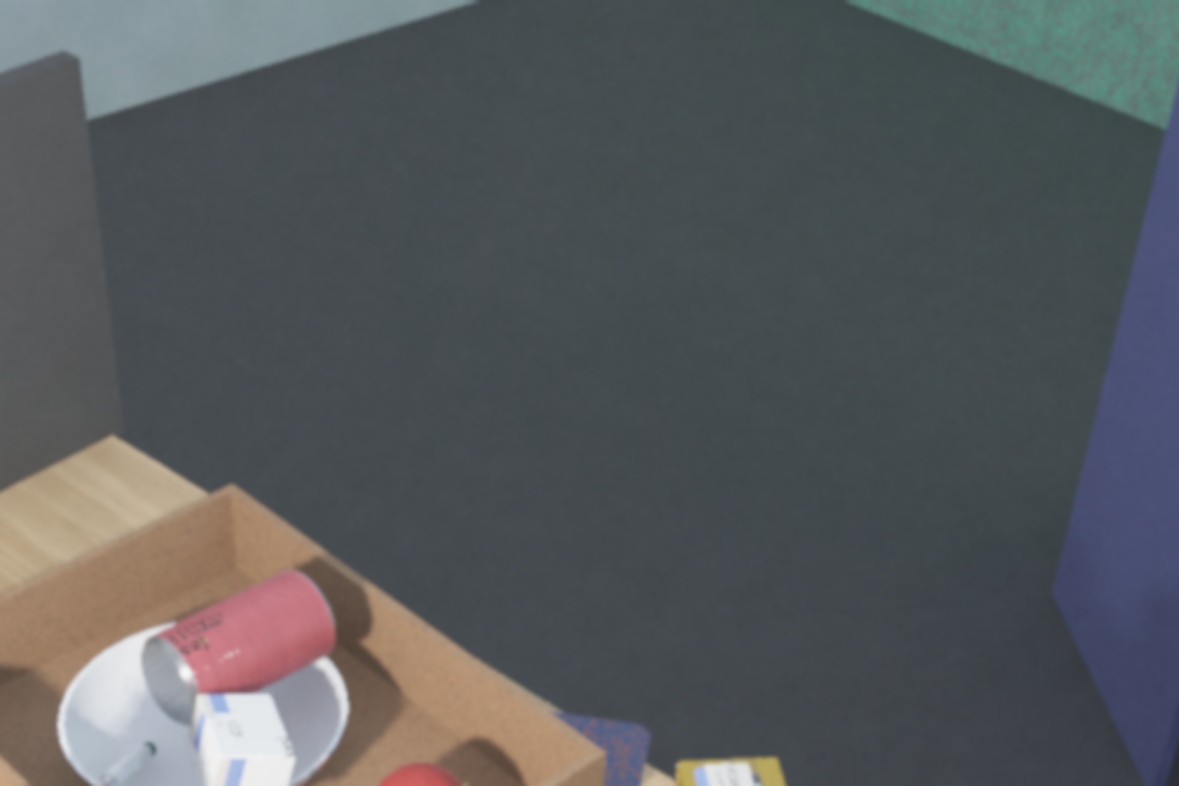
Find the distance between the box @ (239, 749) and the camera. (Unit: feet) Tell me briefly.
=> The box @ (239, 749) sits about 4 feet away.
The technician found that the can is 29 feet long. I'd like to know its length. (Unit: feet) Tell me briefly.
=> Roughly 0.4 feet. The 29 feet figure must have the wrong number or unit.
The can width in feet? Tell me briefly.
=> That'd be about 0.2 feet.
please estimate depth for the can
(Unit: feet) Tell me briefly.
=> The can sits about 4.2 feet away.
